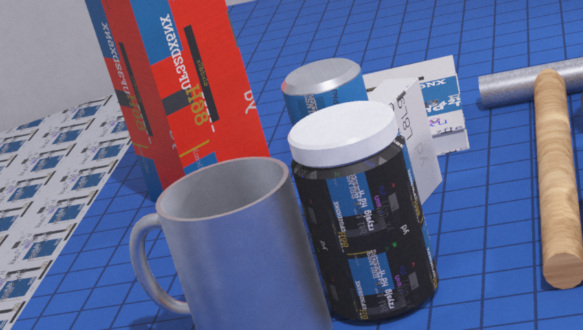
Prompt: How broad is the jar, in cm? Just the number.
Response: 7

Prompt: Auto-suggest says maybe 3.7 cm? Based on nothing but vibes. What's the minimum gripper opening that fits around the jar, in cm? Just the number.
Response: 7

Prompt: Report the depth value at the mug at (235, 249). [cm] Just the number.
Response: 73.9

